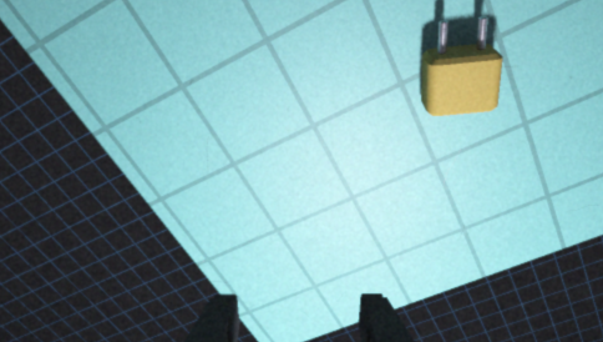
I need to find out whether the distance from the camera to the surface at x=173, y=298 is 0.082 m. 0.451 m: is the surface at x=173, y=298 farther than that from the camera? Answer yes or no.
yes
